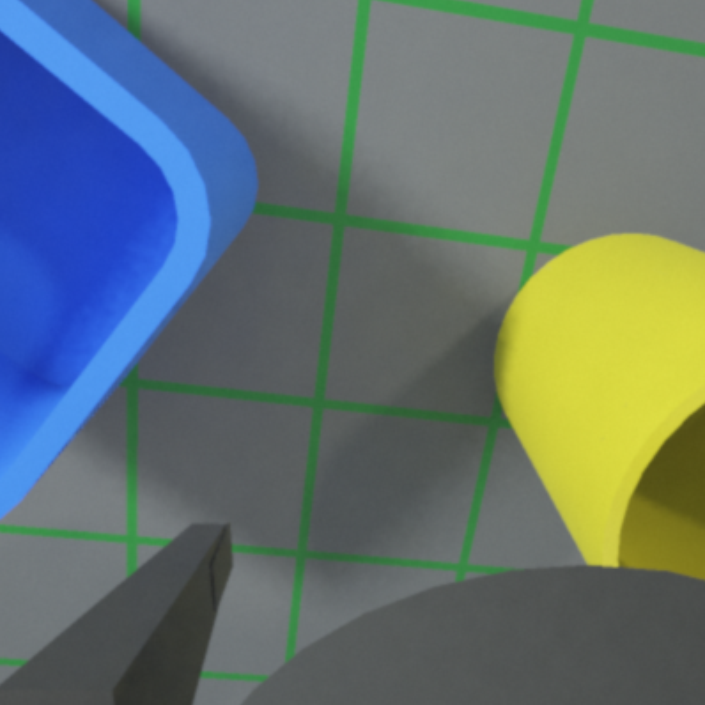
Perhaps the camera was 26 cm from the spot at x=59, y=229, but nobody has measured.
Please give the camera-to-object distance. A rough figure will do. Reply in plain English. The depth is 20 cm.
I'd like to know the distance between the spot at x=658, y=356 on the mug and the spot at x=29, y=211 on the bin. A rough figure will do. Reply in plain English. I get 17 cm.
